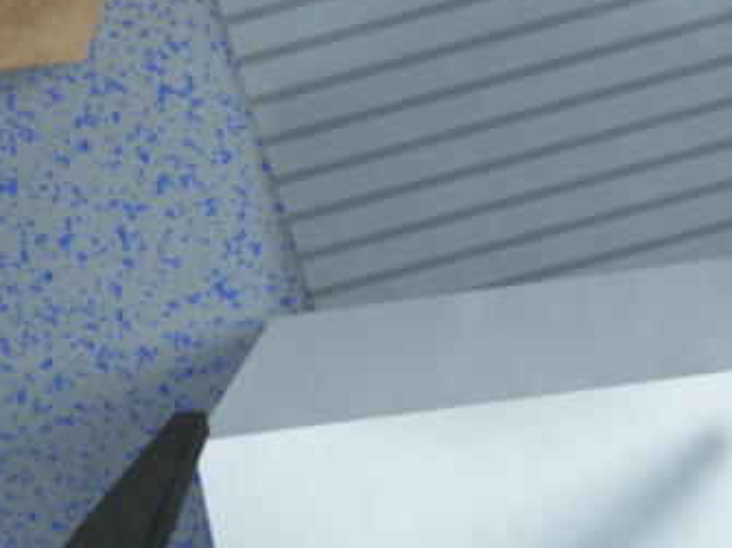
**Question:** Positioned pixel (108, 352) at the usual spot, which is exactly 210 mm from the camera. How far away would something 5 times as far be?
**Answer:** 1050 mm

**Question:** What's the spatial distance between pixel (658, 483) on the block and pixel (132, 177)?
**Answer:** 122 mm

